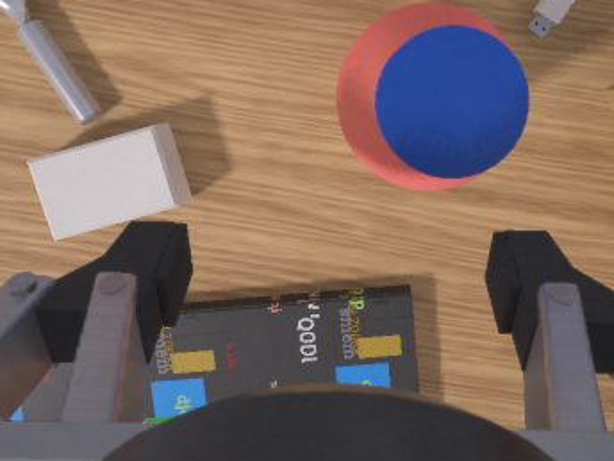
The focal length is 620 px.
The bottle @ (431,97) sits 11.6 centimeters from the camera.
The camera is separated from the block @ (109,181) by 23.9 centimeters.
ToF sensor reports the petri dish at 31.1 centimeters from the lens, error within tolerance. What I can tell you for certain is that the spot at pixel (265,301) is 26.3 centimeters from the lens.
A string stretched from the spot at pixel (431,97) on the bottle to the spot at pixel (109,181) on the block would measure 15.8 centimeters.
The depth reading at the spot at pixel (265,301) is 26.3 centimeters.
